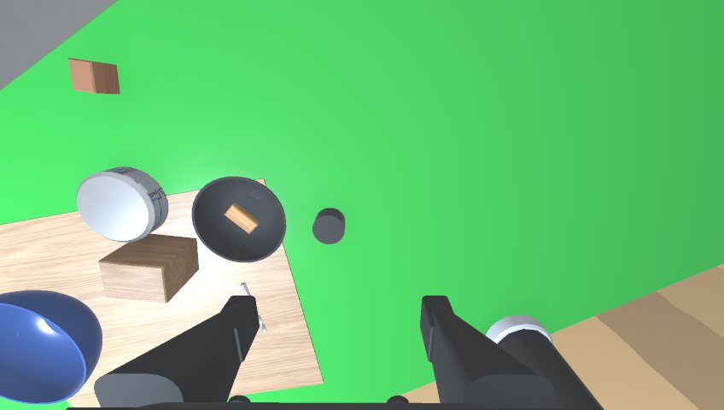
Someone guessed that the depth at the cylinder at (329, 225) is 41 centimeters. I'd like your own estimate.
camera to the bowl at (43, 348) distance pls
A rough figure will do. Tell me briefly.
Roughly 42 centimeters.

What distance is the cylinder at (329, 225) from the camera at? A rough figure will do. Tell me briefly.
Its depth is about 35 centimeters.

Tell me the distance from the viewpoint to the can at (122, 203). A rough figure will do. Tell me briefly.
Depth: 33 centimeters.

